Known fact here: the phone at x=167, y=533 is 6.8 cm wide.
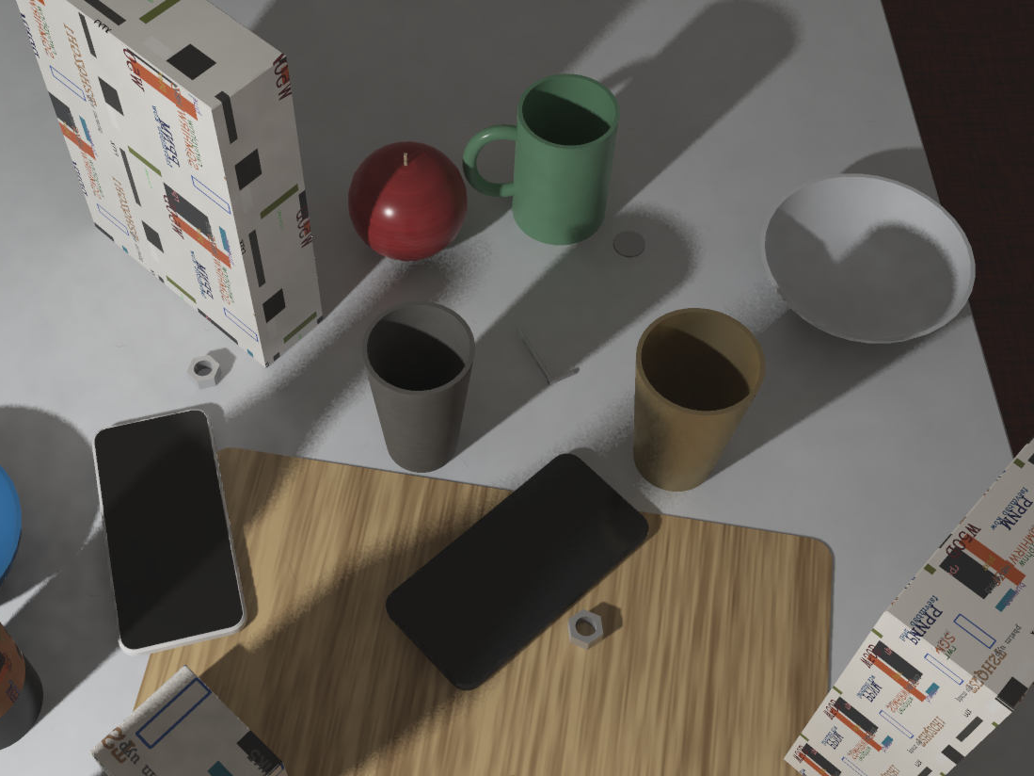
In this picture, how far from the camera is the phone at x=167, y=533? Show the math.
True span = 6.8 cm (your figure)
Opposite edges: (105, 543), (229, 520)
Span in the image = √((229 − 105)² + (543 − 520)²) = 126 px
Focal length ≈ 1360 px
Distance = focal length × true span / span in the image = 1360 × 6.8 / 126 = 73.4 cm
